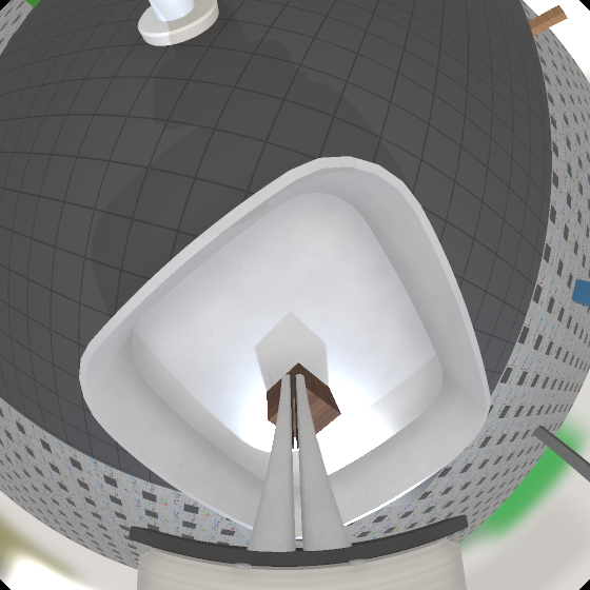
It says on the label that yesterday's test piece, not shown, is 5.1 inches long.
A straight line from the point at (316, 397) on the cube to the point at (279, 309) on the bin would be 3.2 inches long.
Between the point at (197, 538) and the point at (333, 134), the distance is 101.7 inches.
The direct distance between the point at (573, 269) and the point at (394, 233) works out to 100 inches.
